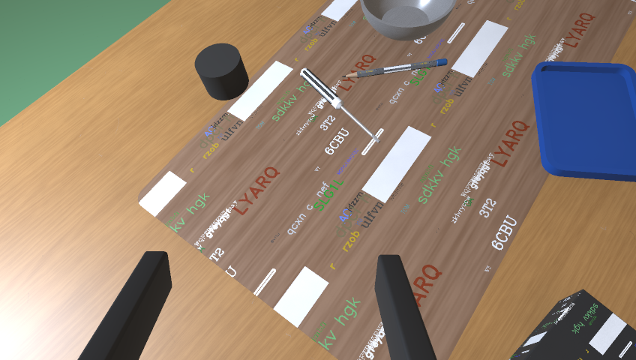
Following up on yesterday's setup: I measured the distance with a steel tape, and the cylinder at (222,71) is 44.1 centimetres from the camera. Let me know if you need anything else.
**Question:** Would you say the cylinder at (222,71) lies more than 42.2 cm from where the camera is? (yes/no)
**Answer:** Yes

